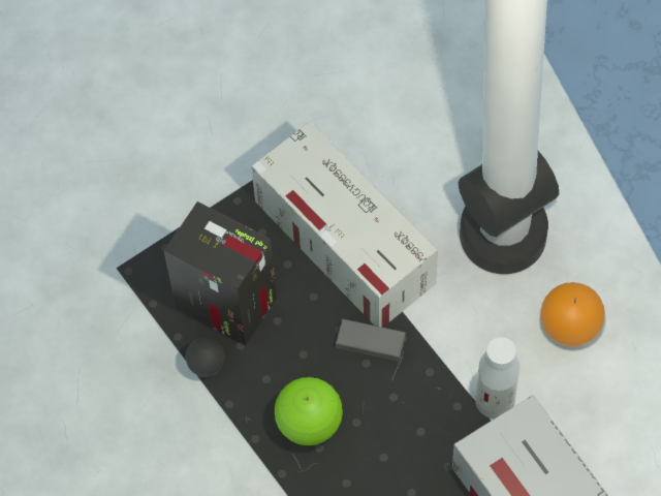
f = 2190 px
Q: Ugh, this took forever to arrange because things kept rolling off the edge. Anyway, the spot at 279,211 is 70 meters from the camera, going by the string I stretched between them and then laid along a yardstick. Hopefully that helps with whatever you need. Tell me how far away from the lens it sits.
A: About 2.43 meters, going by the photo. Is 70 meters a typo?
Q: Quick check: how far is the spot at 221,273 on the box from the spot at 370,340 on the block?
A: 0.21 meters
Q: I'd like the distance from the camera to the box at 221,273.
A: 2.28 meters
